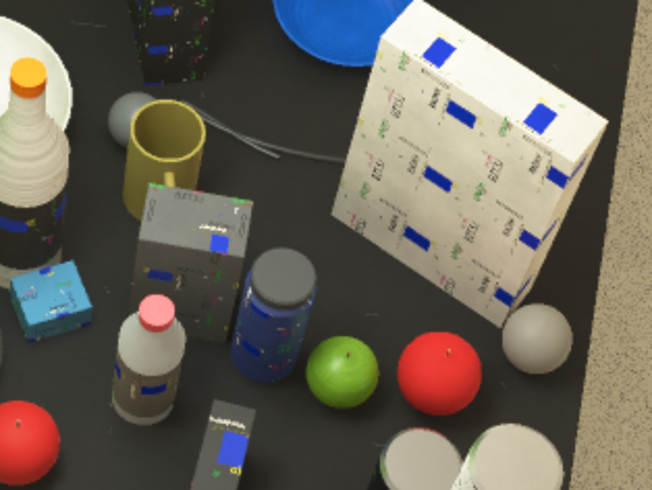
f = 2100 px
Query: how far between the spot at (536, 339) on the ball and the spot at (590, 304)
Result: I'd say 0.12 m.
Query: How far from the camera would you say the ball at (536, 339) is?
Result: That's 1.96 m.
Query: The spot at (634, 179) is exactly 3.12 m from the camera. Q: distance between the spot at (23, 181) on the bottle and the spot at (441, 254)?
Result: 0.42 m
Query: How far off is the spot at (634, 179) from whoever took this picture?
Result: The camera is 3.12 m from the spot at (634, 179).
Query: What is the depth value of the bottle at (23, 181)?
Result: Depth: 1.82 m.
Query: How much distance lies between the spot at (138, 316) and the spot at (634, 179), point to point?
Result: 1.45 m
